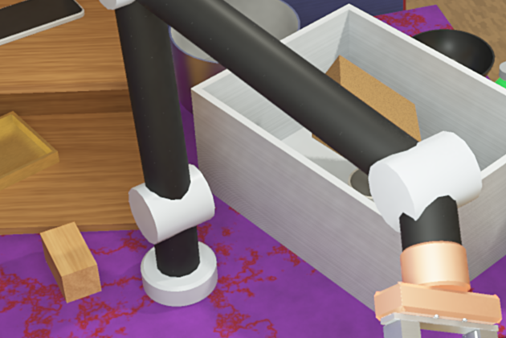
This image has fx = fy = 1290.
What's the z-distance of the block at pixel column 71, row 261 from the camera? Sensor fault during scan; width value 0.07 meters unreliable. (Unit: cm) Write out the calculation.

Physical size ≈ 5.5 cm
Edge pixels: (51, 271), (90, 252)
Size in the image = √((90 − 51)² + (271 − 252)²) = 43 px
Distance from the camera = focal length × physical size / size in the image = 1290 × 5.5 / 43 = 165.0 cm
